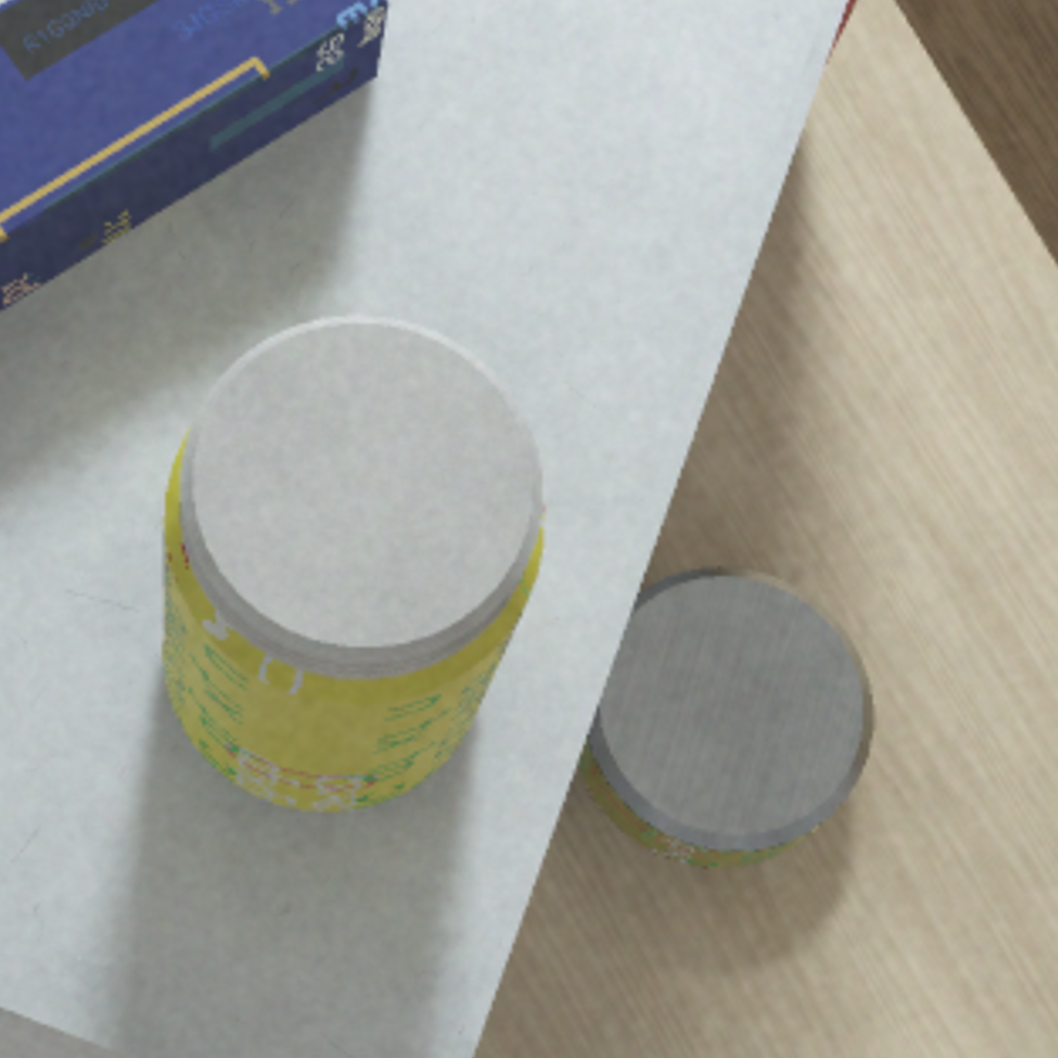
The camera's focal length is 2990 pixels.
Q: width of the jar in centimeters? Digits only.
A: 6.1
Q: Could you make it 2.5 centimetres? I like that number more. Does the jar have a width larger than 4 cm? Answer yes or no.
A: yes
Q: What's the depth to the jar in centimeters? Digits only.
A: 46.8
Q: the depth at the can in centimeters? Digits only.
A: 86.6
